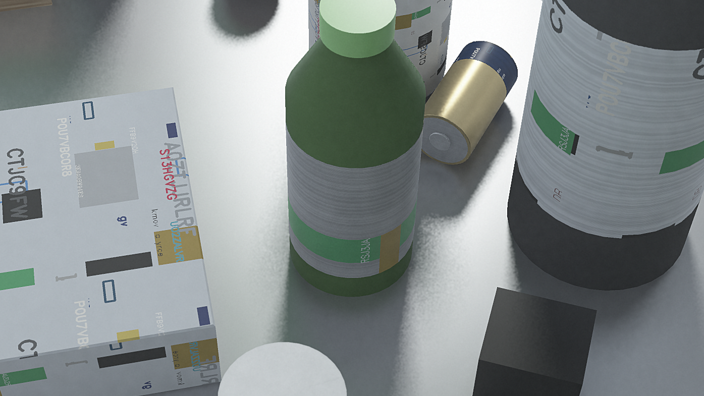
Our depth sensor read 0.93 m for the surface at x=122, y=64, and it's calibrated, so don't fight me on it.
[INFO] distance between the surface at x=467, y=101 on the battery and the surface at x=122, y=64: 0.257 m
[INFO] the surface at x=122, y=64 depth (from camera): 0.93 m
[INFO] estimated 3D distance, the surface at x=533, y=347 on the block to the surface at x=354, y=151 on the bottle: 0.147 m
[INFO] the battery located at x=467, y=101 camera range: 0.853 m
